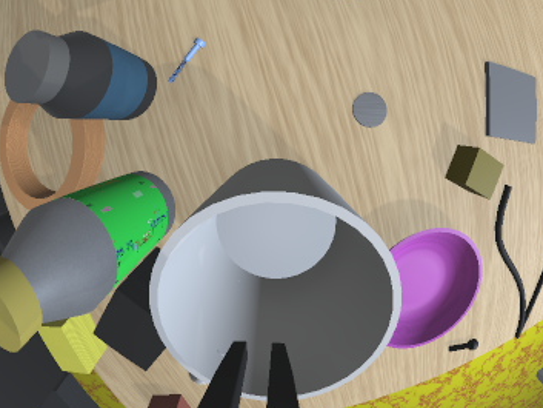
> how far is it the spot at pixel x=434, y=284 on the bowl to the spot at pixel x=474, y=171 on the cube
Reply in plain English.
Taking depth into account, the spot at pixel x=434, y=284 on the bowl and the spot at pixel x=474, y=171 on the cube are 9.4 cm apart.
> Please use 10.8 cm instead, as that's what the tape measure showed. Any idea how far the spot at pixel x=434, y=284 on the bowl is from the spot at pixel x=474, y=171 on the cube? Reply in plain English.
In the real scene, the spot at pixel x=434, y=284 on the bowl and the spot at pixel x=474, y=171 on the cube are separated by 10.8 cm, point to point.
